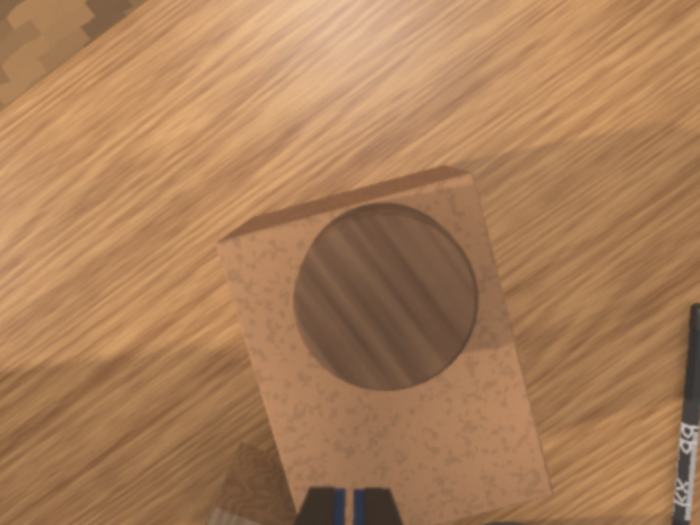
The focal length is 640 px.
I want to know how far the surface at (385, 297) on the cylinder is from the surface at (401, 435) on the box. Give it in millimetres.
Roughly 55 millimetres
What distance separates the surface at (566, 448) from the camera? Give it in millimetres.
Roughly 275 millimetres
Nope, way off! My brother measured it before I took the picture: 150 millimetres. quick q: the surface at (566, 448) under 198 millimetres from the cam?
Yes
